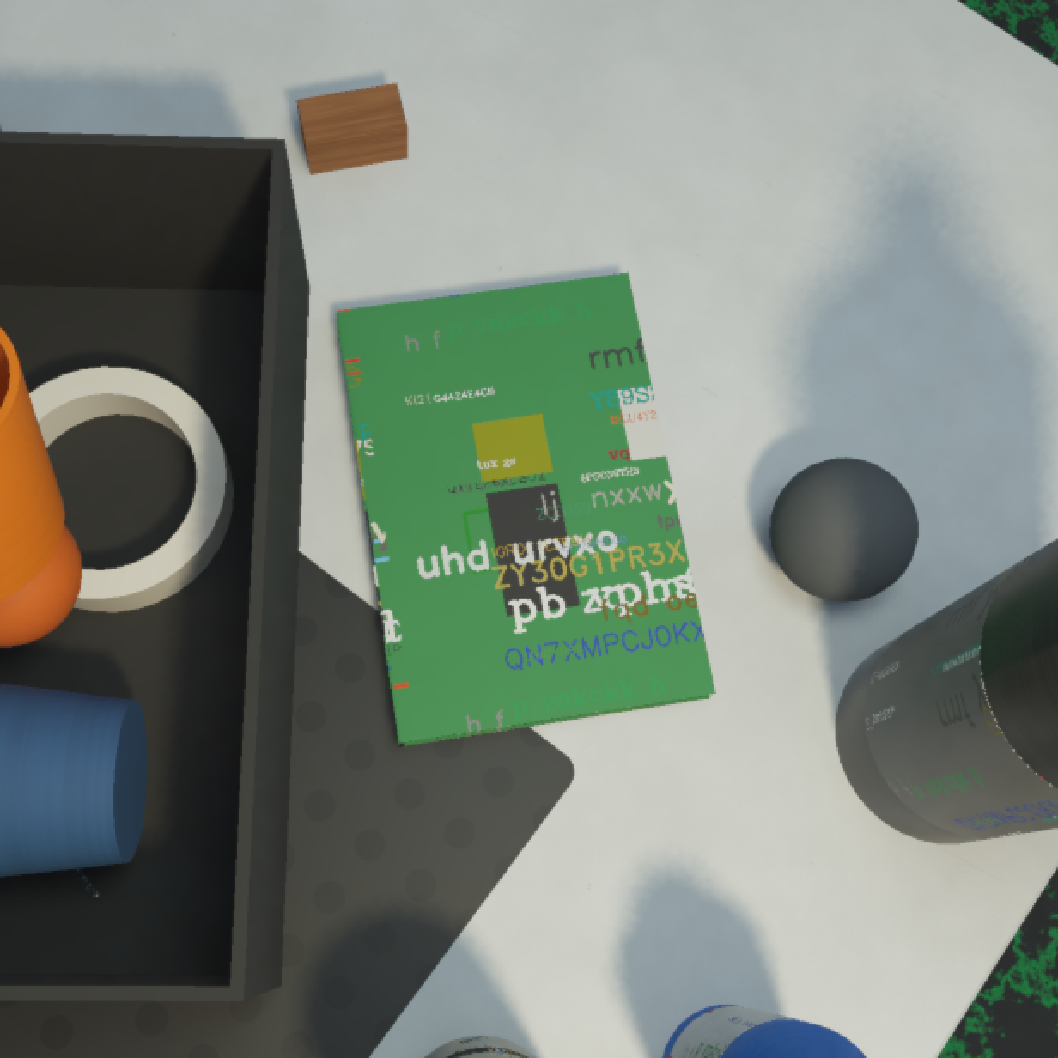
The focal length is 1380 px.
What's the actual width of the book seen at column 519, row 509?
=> 13cm
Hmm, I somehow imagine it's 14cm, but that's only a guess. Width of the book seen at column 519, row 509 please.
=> 13cm
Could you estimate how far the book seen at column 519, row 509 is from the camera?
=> 58.4cm
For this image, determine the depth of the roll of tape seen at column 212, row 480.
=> 56.7cm
